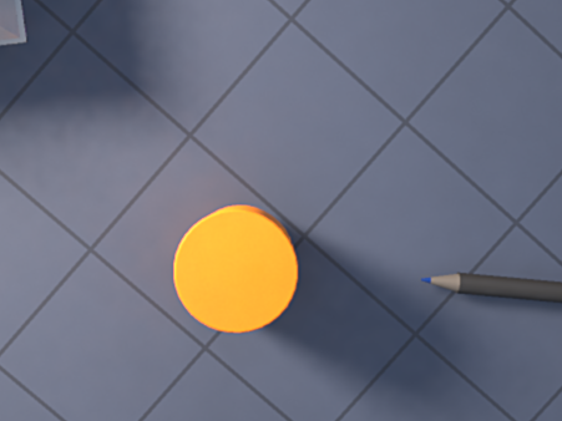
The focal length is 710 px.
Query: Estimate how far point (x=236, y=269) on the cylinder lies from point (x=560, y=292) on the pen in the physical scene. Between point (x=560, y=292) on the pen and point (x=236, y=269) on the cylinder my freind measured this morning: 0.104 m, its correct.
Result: 0.104 m
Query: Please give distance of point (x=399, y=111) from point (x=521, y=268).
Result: 0.064 m
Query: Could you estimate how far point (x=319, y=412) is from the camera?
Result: 0.228 m
